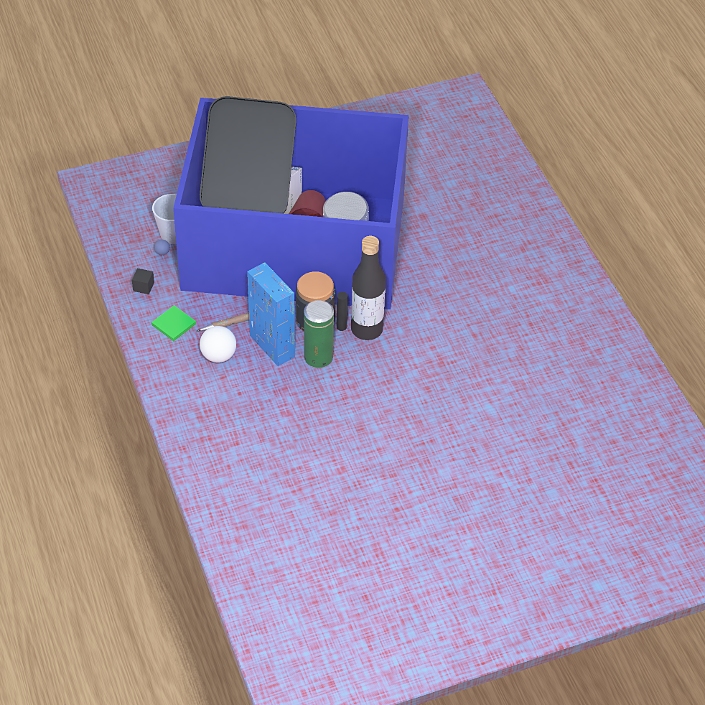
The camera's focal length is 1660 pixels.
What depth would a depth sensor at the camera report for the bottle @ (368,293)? 298 centimeters
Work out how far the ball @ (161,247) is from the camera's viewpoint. 319 centimeters
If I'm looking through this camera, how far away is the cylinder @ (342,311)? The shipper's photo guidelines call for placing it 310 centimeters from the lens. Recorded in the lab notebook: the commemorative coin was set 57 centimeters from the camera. 305 centimeters
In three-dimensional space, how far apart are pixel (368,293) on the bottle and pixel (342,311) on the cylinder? 9 centimeters
